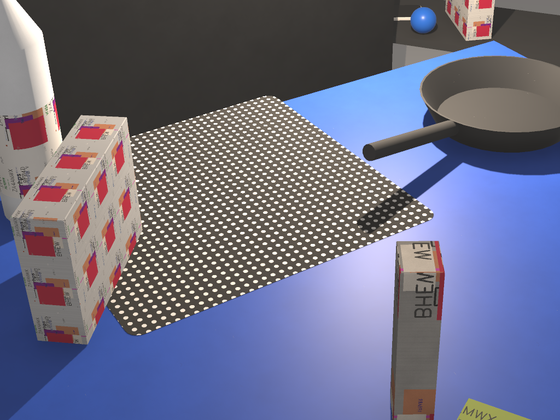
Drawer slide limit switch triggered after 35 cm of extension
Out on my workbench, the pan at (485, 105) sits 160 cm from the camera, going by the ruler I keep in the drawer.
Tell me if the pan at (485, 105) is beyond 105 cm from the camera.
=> Yes
